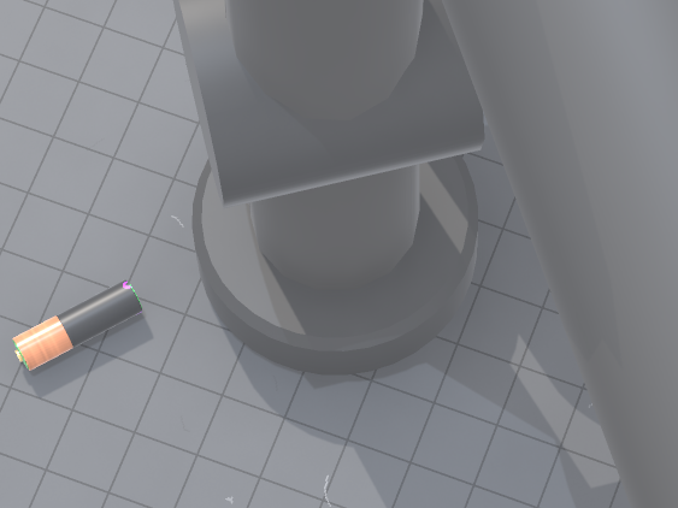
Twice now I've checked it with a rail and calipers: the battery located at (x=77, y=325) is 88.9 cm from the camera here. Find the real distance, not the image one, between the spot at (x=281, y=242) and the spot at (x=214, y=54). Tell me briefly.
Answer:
It comes to 10.7 cm.
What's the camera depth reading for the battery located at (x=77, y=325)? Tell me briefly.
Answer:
From what you told me, 88.9 cm.
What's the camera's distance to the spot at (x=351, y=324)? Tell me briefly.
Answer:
87.1 cm.
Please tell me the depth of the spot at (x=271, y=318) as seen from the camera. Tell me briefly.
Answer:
That's 87.2 cm.
